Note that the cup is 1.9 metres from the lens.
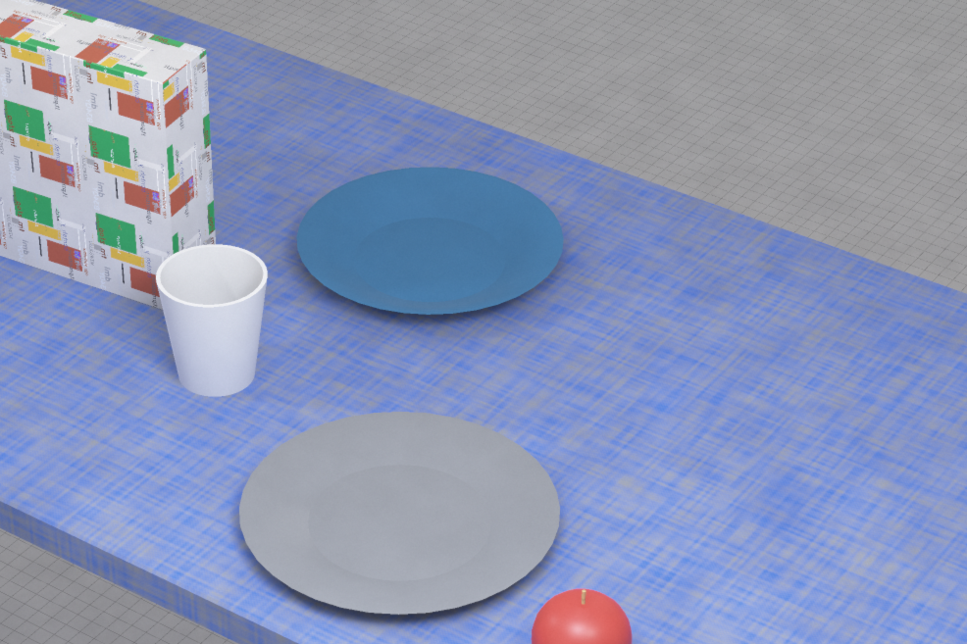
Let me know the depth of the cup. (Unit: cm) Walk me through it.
Depth = 190.0 cm, as given
Answer: 190.0 cm
